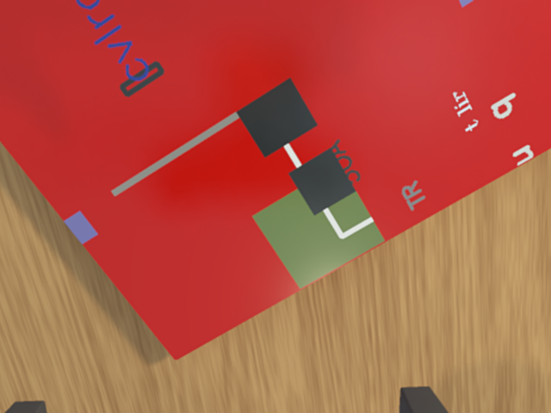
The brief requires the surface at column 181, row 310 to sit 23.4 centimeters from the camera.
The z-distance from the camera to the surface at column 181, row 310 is 16.3 centimeters.
